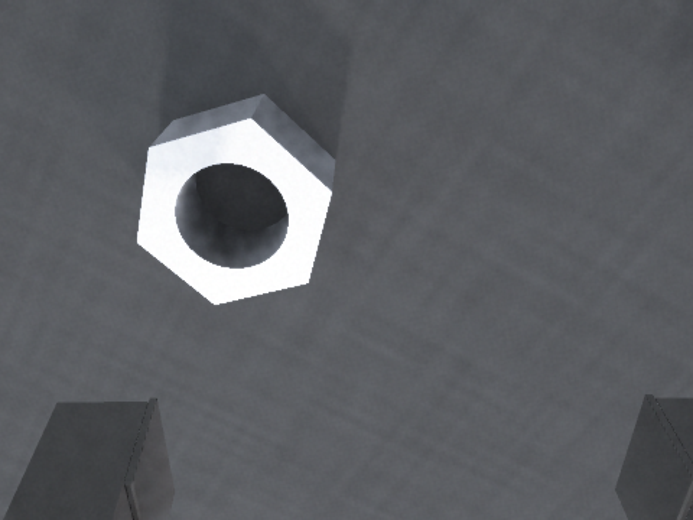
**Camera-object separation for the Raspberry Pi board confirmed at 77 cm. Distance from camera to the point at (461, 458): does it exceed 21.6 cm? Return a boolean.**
False

